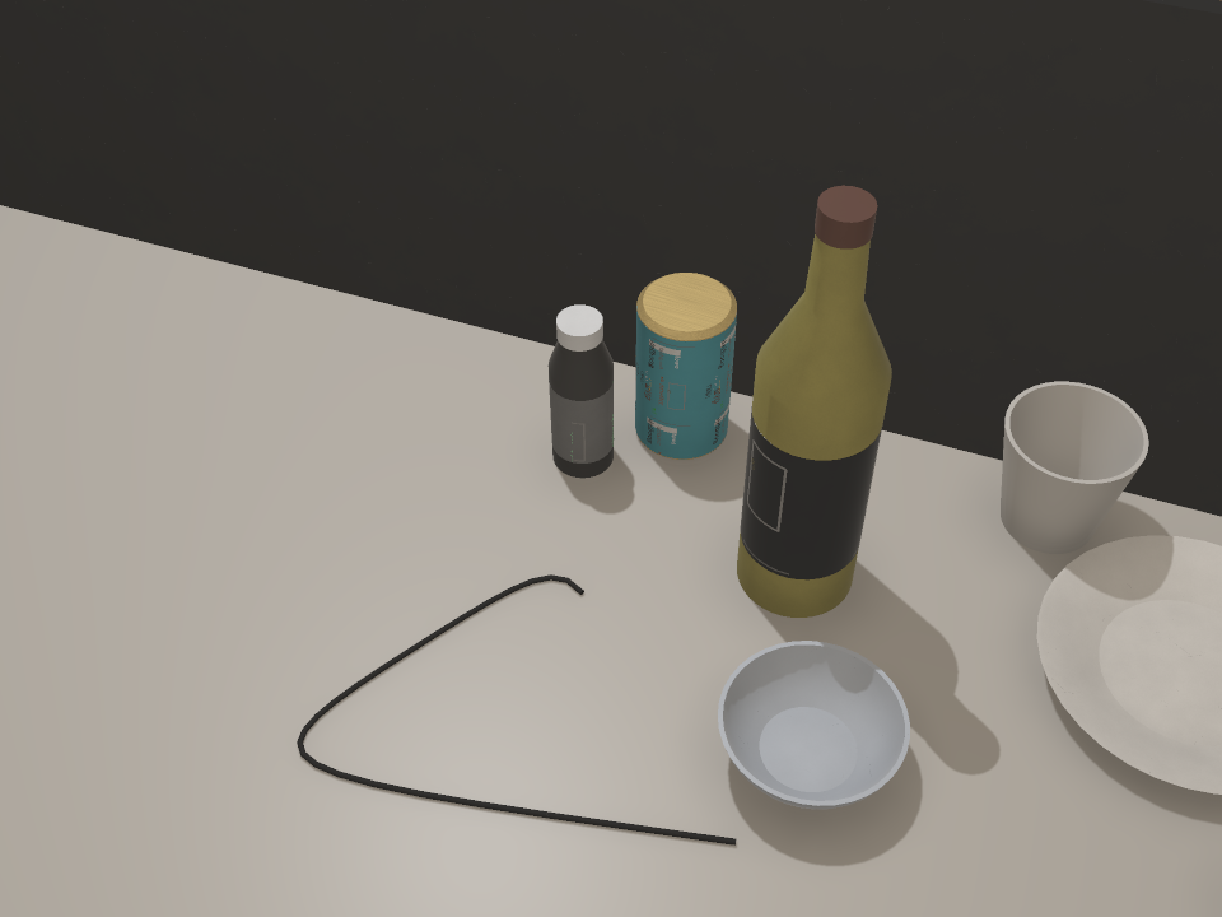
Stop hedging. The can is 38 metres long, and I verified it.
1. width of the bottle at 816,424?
0.073 metres
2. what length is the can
It looks closer to 0.131 metres, so I'd double-check that 38 metres.
